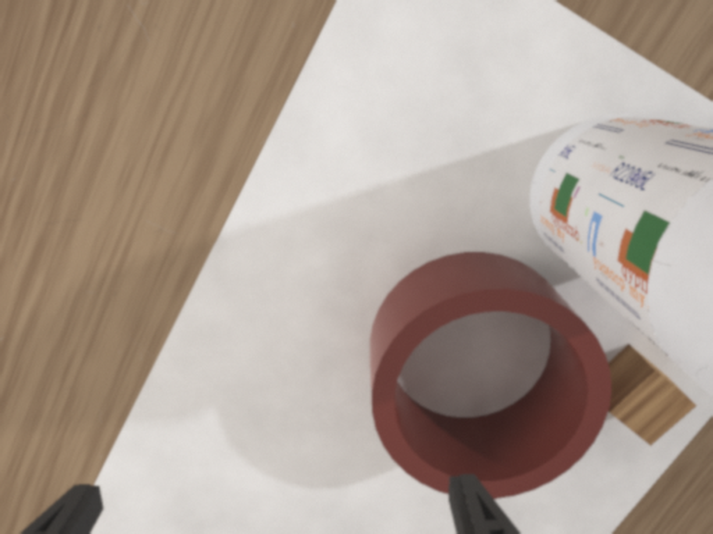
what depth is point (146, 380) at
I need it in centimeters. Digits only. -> 28.5
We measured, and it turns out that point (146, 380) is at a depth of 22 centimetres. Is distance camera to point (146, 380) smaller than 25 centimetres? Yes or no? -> Yes.
